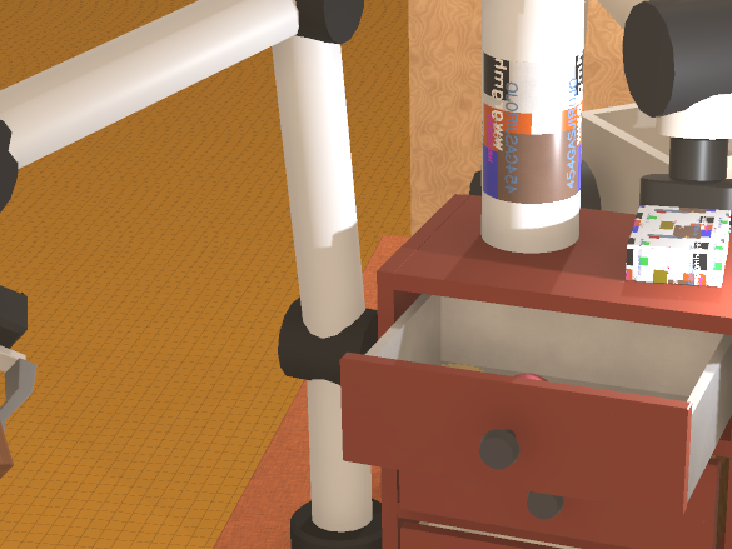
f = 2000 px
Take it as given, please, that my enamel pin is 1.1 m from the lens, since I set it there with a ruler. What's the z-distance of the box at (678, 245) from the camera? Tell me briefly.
Estimated at 1.45 m.
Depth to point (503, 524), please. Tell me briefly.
Maybe 1.52 m.
